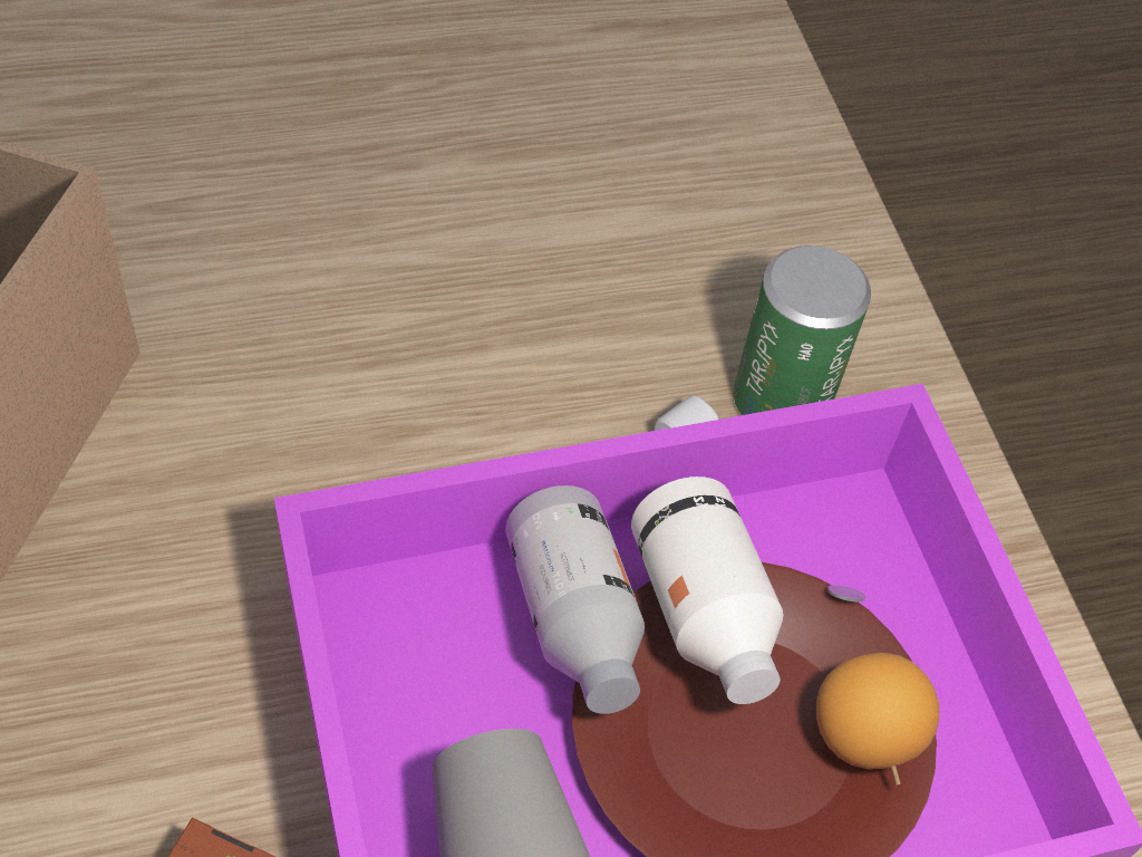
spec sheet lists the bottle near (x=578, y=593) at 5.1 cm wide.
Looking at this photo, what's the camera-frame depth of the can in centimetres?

81.9 cm

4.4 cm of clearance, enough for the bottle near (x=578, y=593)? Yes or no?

No

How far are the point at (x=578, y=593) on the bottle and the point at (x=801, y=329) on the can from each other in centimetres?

19.2 cm

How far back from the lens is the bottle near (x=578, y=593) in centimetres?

74.9 cm

